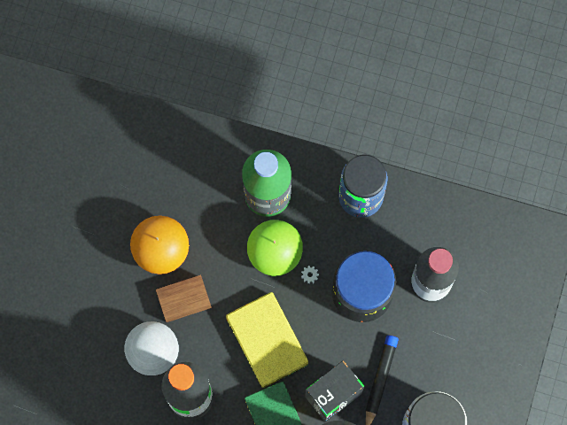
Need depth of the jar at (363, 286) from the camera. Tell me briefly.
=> The camera depth at the jar at (363, 286) is 2.36 m.
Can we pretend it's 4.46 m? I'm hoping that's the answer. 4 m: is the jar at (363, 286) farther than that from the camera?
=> no
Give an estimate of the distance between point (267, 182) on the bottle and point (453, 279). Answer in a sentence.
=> Going straight from point (267, 182) on the bottle to point (453, 279) covers 0.27 m.
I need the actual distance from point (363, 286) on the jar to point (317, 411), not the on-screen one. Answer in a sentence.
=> The 3D distance between point (363, 286) on the jar and point (317, 411) comes to 0.19 m.
